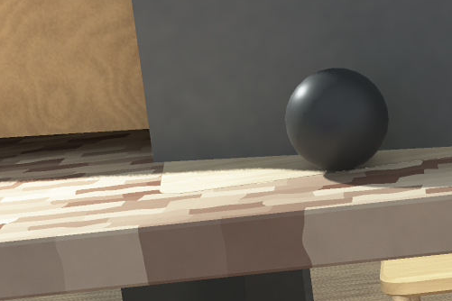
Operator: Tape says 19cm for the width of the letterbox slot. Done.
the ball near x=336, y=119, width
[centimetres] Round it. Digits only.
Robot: 6
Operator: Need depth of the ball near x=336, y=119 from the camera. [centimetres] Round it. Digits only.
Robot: 82
